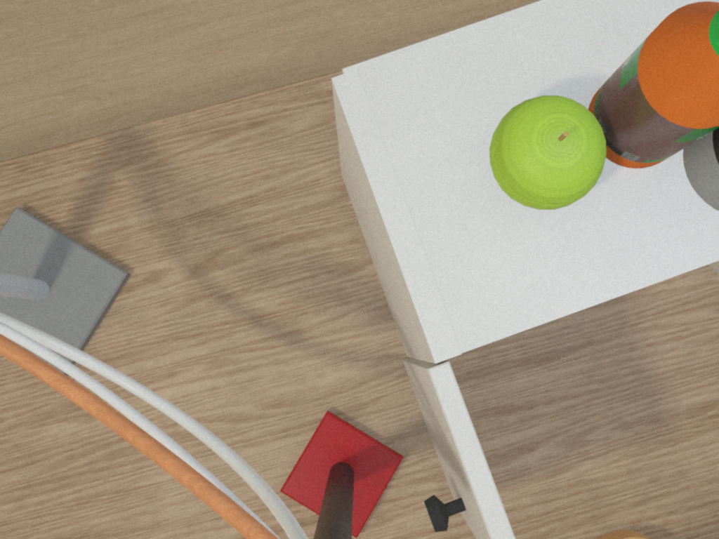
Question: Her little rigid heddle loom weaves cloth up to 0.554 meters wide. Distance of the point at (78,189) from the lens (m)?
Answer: 0.745 meters

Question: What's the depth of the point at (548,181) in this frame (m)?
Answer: 0.415 meters

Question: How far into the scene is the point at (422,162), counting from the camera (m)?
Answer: 0.471 meters

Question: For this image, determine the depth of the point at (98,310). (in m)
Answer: 0.718 meters

